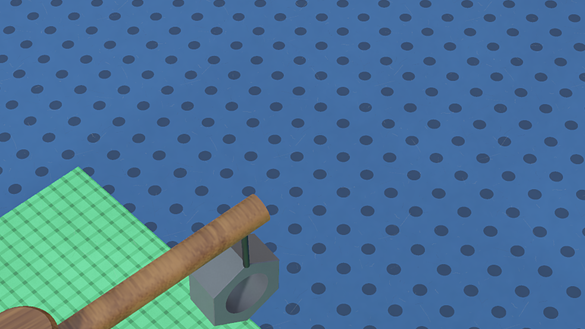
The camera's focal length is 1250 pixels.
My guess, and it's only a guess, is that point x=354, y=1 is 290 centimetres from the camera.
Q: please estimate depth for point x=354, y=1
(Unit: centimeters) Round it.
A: 233
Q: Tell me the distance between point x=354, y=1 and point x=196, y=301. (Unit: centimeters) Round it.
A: 188
